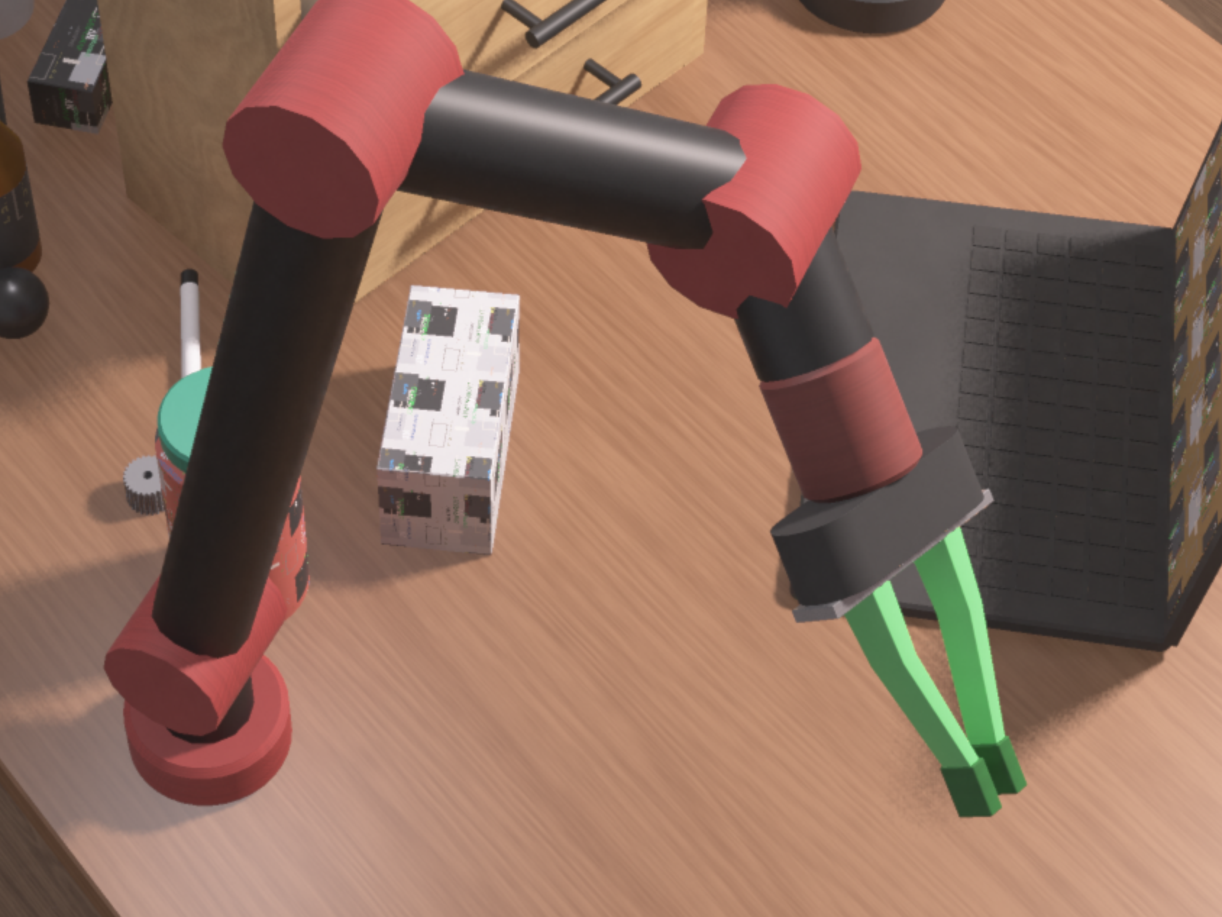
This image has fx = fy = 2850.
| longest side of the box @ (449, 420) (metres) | 0.15 |
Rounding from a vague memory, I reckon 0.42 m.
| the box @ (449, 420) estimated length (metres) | 0.15 |
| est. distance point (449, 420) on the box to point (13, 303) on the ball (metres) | 0.28 |
